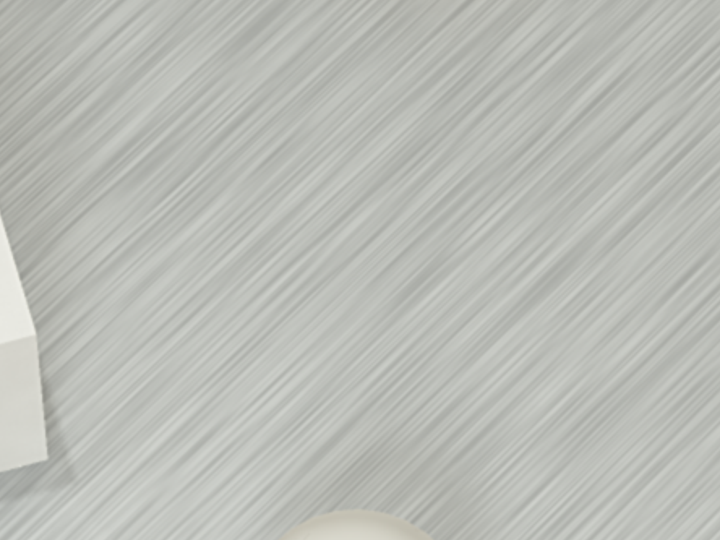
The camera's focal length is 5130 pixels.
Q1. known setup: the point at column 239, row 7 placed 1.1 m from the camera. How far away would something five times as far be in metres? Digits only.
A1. 5.5

